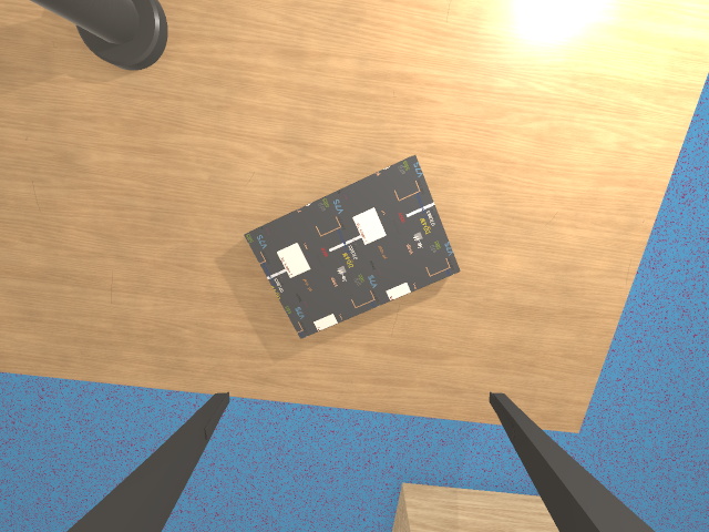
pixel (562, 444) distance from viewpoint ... 129.5 centimeters
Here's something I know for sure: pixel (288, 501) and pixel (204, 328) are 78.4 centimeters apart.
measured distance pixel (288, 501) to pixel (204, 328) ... 78.4 centimeters
